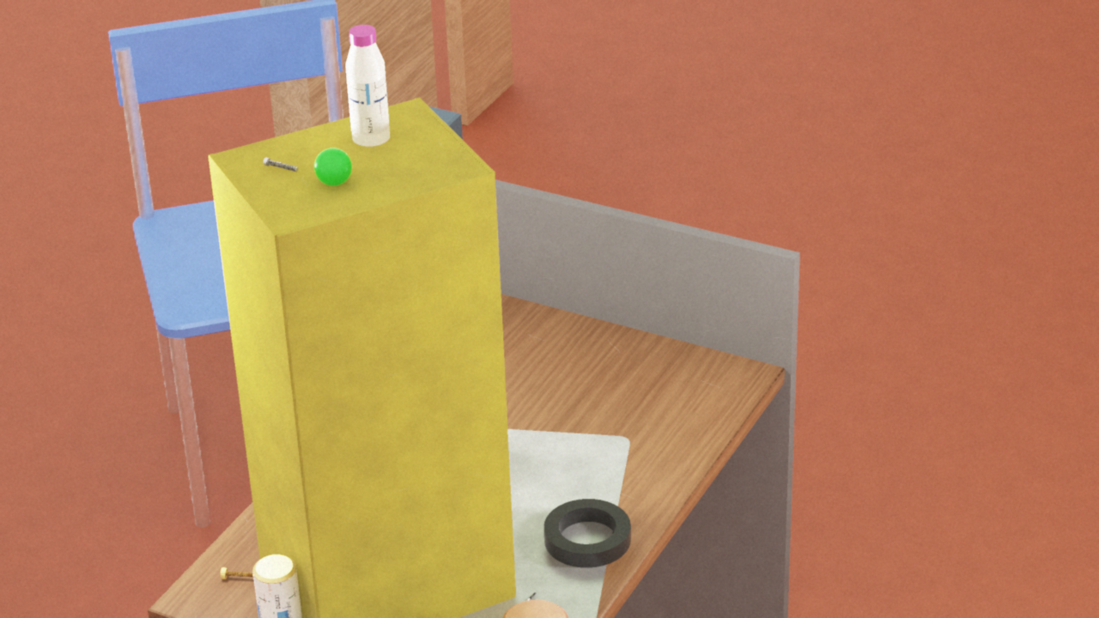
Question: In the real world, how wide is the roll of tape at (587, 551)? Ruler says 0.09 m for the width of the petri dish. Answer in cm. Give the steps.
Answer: Distance from the camera ≈ 314.2 cm
Opposite edges: (544, 533), (630, 533)
Size in pixels = 630 - 544 = 86 px
Focal length ≈ 2390 px
Actual size = distance from the camera × size in pixels / focal length = 314.2 × 86 / 2390 = 11.3 cm
